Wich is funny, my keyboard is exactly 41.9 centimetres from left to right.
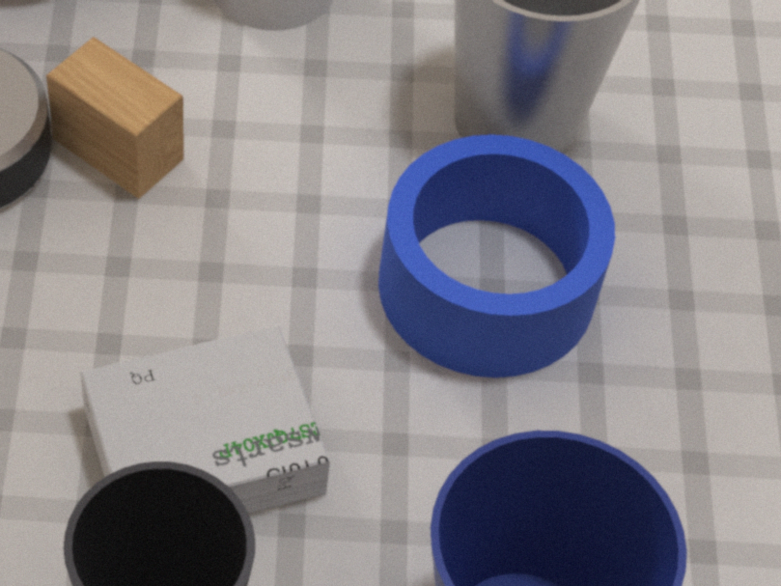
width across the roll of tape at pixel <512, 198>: 9.4 centimetres
